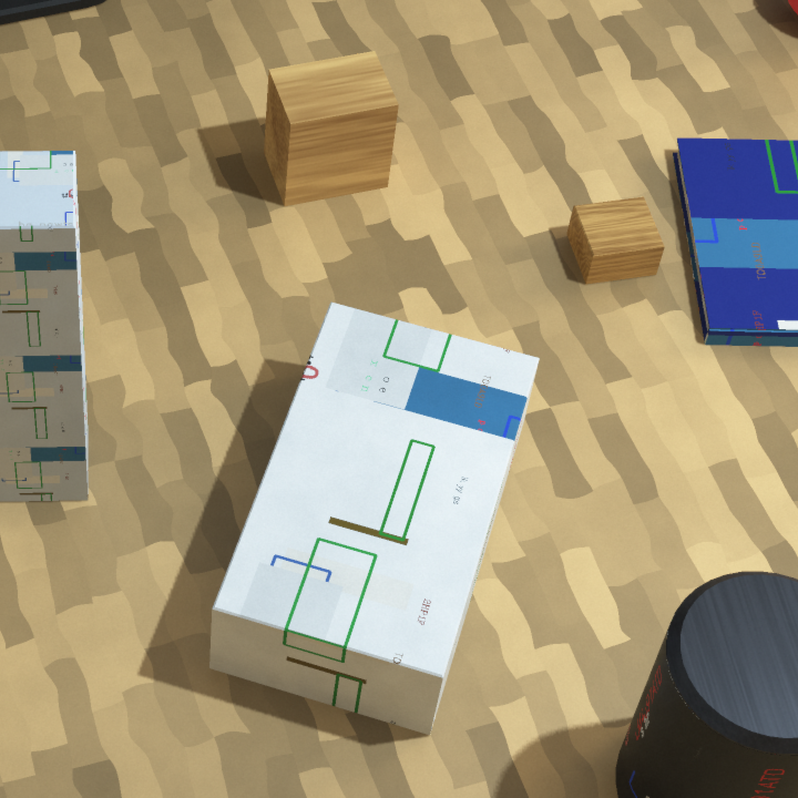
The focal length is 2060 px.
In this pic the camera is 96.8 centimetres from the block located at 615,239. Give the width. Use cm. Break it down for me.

Depth = 96.8 cm (your figure)
Opposite edges: (572, 246), (658, 234)
Apparent size = √((658 - 572)² + (246 - 234)²) = 87 px
True size = depth · apparent size / focal length = 96.8 · 87 / 2060 = 4.1 cm
